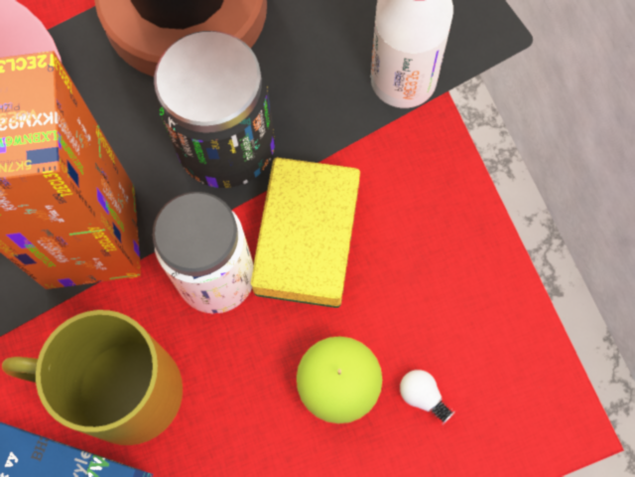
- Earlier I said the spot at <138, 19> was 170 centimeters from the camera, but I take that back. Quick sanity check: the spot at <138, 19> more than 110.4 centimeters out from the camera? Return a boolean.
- false
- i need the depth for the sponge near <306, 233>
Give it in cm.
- The scene depth at the sponge near <306, 233> is 65 centimeters.
